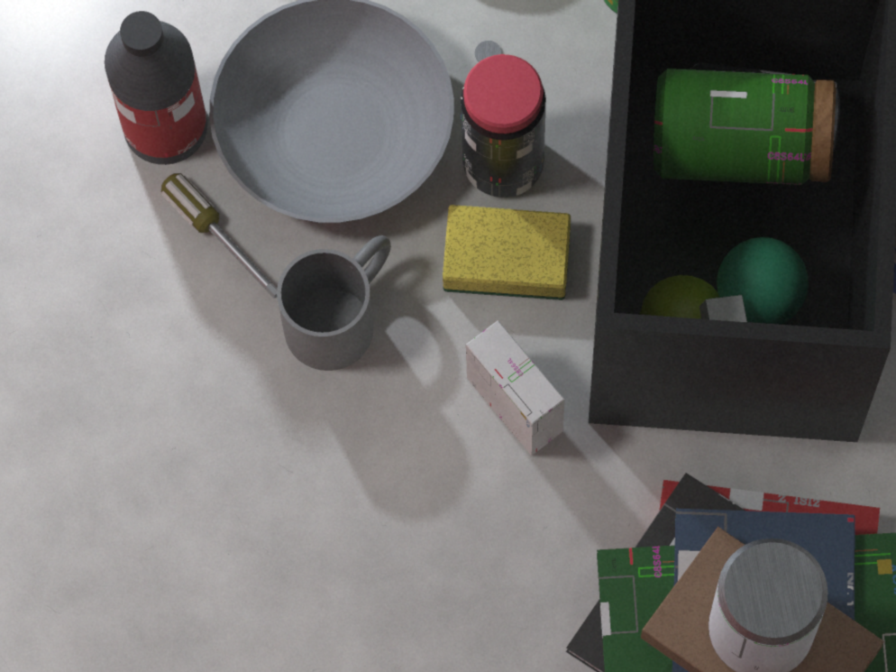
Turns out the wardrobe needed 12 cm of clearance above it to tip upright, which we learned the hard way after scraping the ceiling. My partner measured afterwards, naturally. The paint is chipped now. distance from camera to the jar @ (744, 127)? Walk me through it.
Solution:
True size ≈ 7.7 cm
Endpoints: (741, 182), (747, 73)
Size in pixels = √((747 − 741)² + (182 − 73)²) = 109 px
Focal length ≈ 3310 px
Depth = focal length × true size / size in pixels = 3310 × 7.7 / 109 = 233.8 cm
